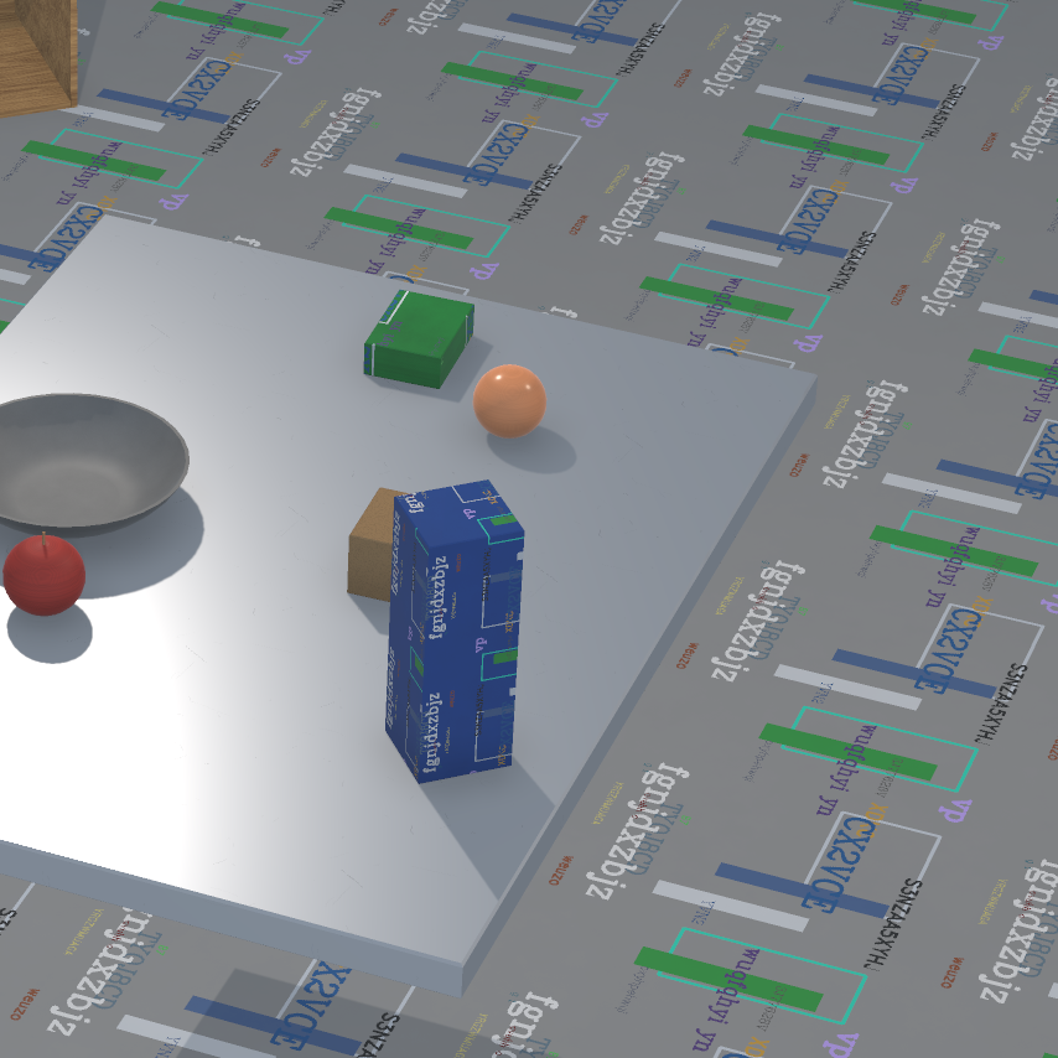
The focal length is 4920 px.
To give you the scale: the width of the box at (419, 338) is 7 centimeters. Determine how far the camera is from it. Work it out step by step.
True size ≈ 7.0 cm (from the question)
Opposite edges: (373, 330), (463, 348)
Apparent size = √((463 - 373)² + (348 - 330)²) = 92 px
Depth = focal length · true size / apparent size = 4920 · 7.0 / 92 = 374.3 cm
